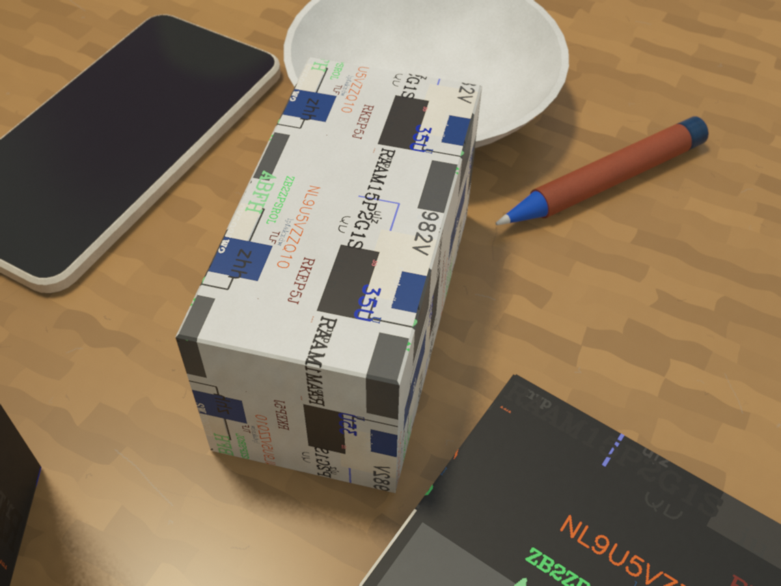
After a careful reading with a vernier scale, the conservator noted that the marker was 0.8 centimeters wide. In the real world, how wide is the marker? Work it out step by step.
Physical size = 0.8 cm (as stated)
So the width is 0.8 cm.
